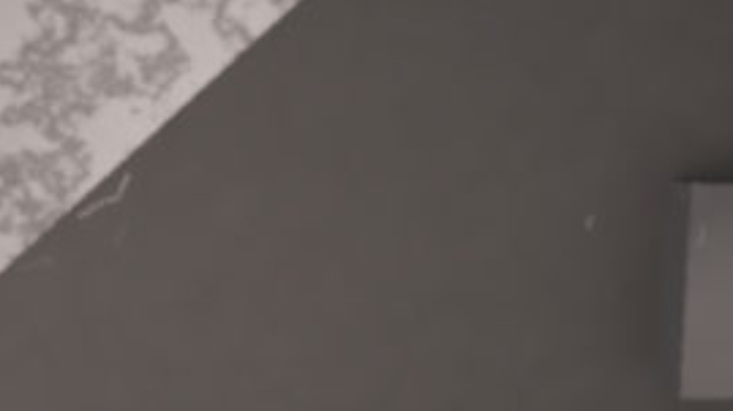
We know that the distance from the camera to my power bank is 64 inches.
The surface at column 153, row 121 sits 42.7 inches from the camera.
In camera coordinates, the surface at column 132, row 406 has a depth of 10.2 inches.
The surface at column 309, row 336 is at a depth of 9.9 inches.
